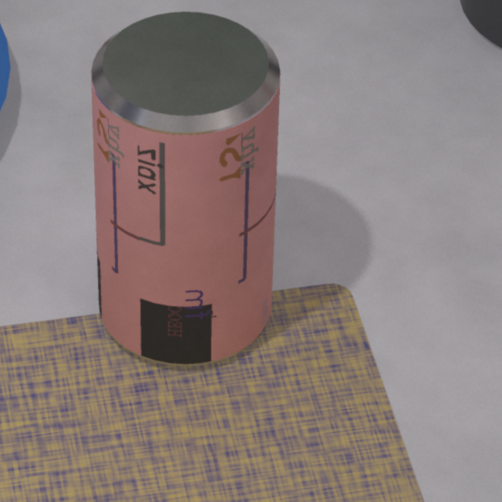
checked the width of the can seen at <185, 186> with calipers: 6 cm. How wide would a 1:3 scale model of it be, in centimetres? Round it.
2 cm.
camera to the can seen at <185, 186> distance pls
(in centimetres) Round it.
73 cm.
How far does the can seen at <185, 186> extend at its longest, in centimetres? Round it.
12 cm.
